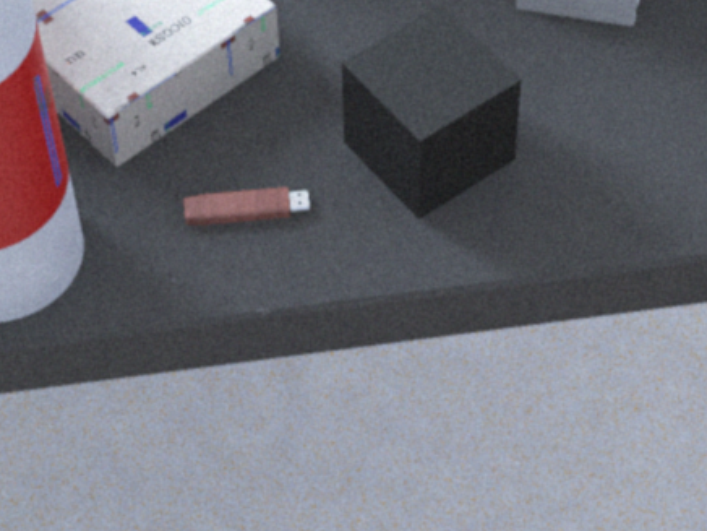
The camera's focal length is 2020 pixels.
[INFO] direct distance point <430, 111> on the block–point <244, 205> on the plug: 7.7 centimetres.
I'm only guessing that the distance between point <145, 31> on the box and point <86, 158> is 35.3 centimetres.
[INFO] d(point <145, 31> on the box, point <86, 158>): 5 centimetres.
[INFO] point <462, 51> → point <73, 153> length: 14.8 centimetres.
